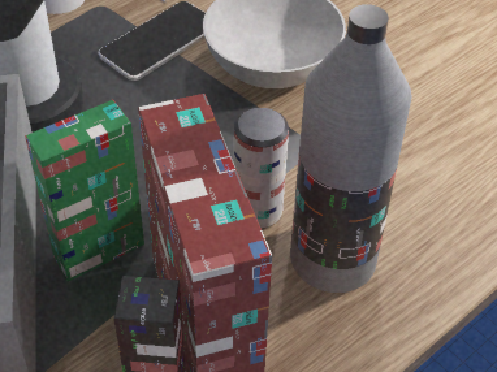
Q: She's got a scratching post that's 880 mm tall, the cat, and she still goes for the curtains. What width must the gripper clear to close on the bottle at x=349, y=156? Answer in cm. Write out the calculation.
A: Distance ≈ 71.1 cm
Edge pixels: (299, 143), (399, 152)
Size in the image = √((399 - 299)² + (152 - 143)²) = 100 px
Focal length ≈ 830 px
Physical size = distance · size in the image / focal length = 71.1 · 100 / 830 = 8.6 cm
